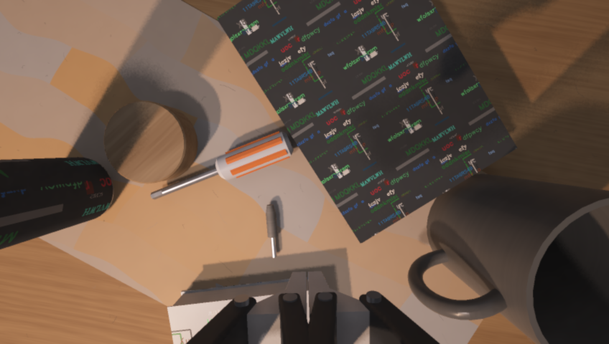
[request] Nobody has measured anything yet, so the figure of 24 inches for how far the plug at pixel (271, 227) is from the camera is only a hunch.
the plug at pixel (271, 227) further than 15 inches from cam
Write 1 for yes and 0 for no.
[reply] 0
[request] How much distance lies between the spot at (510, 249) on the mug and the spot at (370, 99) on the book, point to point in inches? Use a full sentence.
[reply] Going straight from the spot at (510, 249) on the mug to the spot at (370, 99) on the book covers 5 inches.
